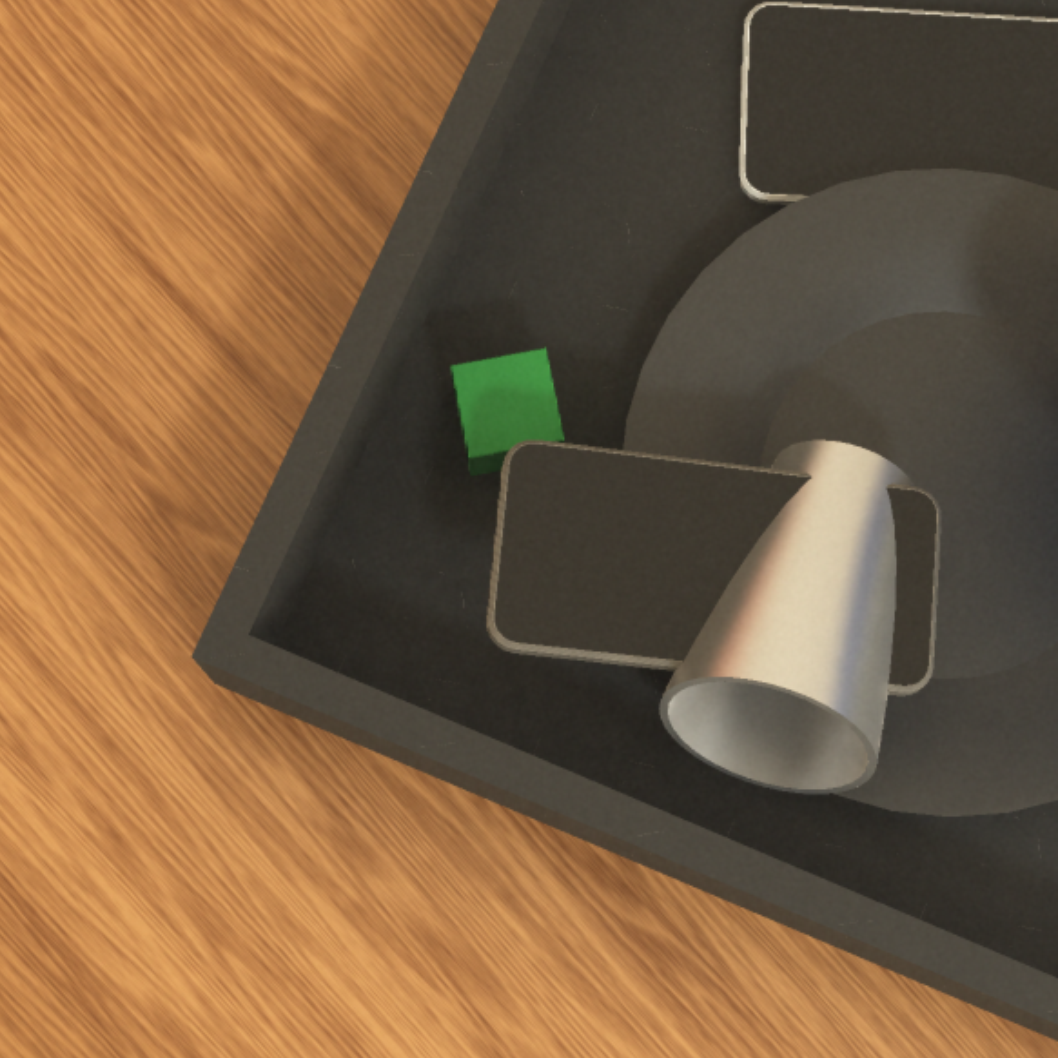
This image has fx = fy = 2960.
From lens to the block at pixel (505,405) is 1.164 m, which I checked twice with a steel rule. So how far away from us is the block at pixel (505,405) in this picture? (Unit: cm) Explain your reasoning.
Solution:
Distance = 116.4 cm, as given
There's nothing to calculate: the depth is 116.4 cm.
